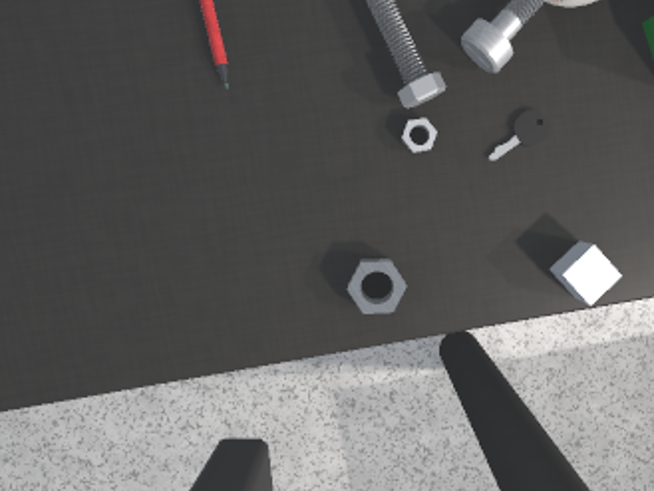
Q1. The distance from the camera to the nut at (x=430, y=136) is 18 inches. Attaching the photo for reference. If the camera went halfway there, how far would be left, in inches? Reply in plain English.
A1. That would be 9 inches.

